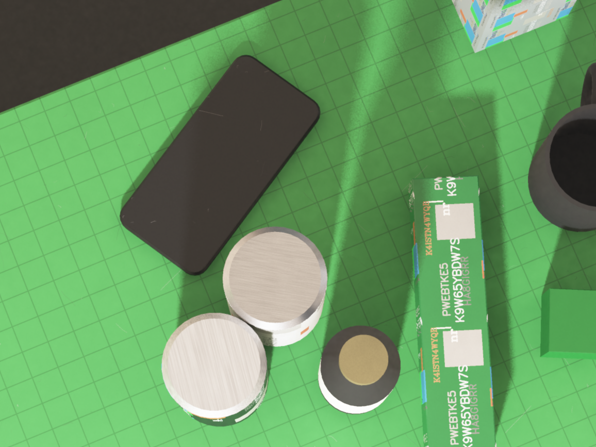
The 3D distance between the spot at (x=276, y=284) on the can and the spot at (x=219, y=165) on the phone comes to 15.5 centimeters.
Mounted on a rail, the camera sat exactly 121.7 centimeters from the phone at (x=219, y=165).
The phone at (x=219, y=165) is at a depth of 121.7 centimeters.
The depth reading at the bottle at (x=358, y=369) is 106.4 centimeters.
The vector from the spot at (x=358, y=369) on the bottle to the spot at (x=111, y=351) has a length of 20.9 centimeters.
